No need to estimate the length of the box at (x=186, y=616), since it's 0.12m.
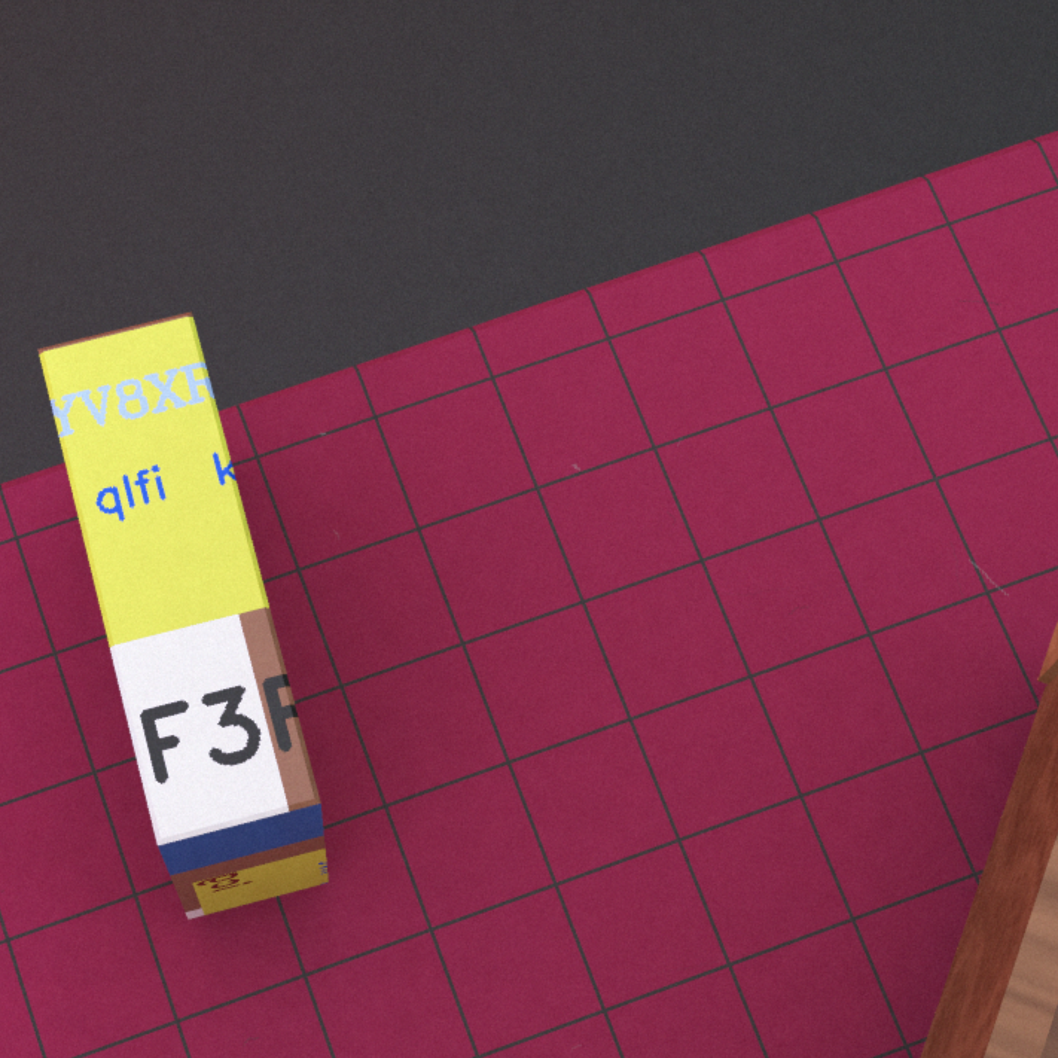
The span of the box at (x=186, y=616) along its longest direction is 0.12m.
